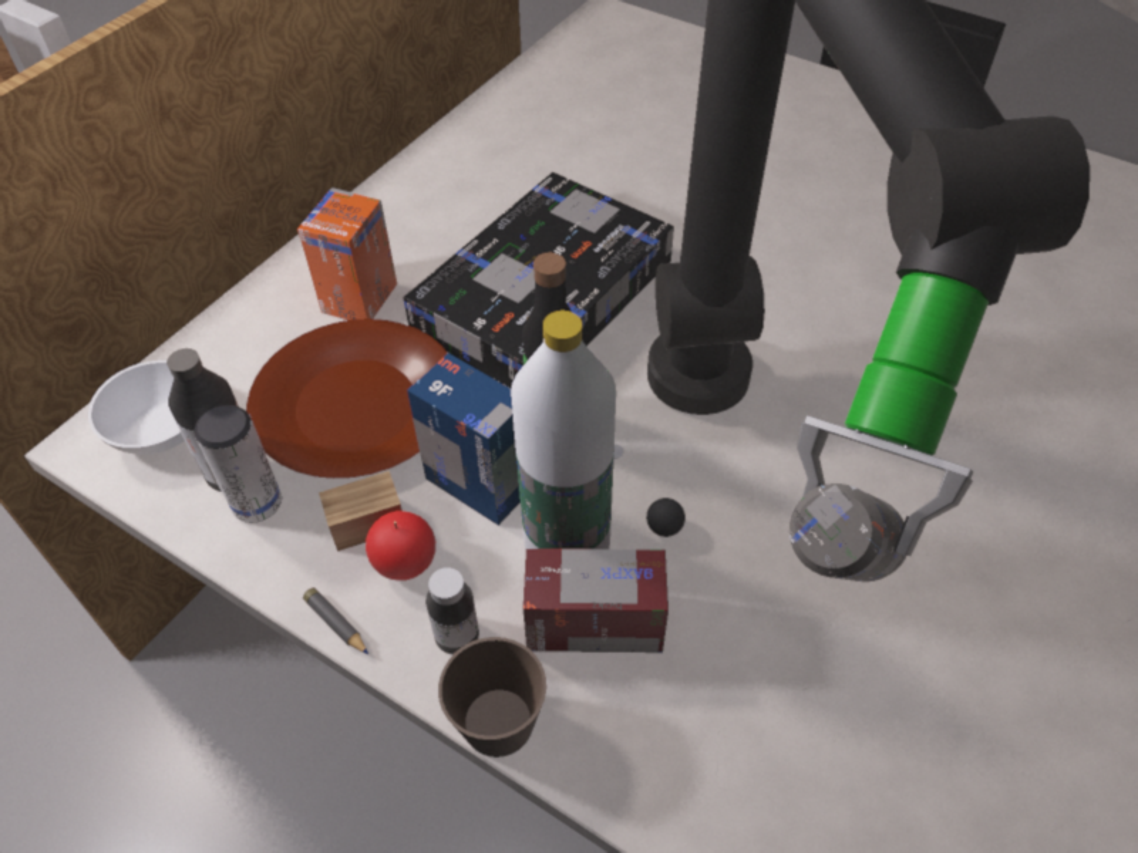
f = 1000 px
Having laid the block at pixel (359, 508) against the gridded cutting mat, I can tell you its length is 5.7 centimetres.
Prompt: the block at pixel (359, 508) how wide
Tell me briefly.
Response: 3.9 centimetres wide.

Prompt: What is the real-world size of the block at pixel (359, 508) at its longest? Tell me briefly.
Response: I'll go with the given 5.7 centimetres.

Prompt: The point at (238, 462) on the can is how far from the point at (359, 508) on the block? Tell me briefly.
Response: I get 9.6 centimetres.

